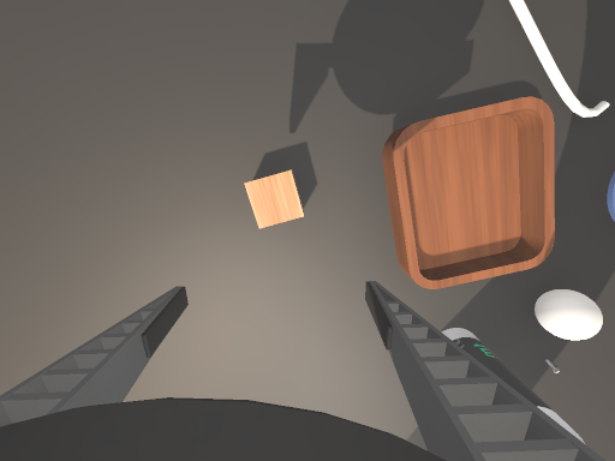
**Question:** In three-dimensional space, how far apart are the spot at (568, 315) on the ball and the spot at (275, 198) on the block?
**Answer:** approx. 25.6 cm

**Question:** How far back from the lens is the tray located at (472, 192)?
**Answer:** approx. 22.6 cm

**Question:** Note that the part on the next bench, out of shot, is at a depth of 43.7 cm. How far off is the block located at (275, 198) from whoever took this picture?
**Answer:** approx. 19 cm

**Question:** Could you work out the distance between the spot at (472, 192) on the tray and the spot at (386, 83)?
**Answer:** approx. 11.5 cm

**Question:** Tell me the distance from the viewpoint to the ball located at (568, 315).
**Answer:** approx. 21.9 cm

